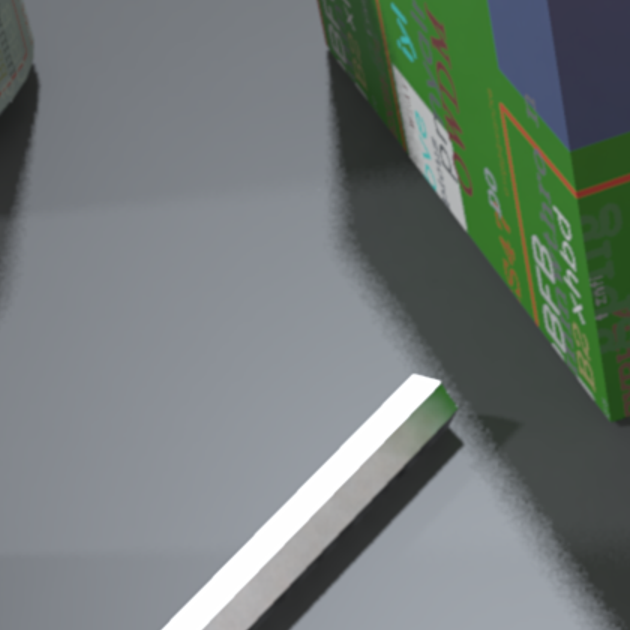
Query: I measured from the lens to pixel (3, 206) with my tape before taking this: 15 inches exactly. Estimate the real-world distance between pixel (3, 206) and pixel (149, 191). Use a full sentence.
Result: Measured in 3D, the distance from pixel (3, 206) to pixel (149, 191) is 0.8 inches.
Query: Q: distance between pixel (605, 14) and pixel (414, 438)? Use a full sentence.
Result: Between pixel (605, 14) and pixel (414, 438), the distance is 2 inches.
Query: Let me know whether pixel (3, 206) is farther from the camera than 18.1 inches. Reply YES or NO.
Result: NO
